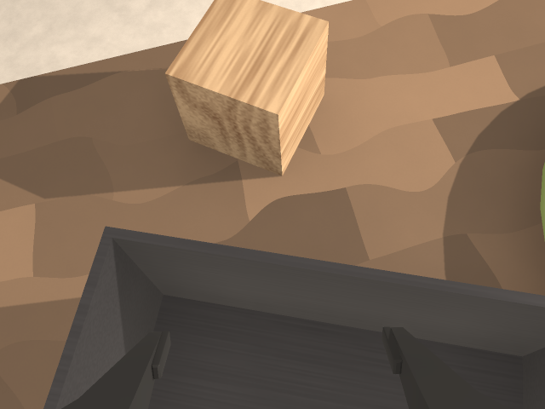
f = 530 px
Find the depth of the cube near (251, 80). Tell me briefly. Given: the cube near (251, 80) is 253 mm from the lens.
The distance from the camera to the cube near (251, 80) is 253 mm.
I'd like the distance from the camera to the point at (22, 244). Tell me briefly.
The point at (22, 244) sits 290 mm from the camera.
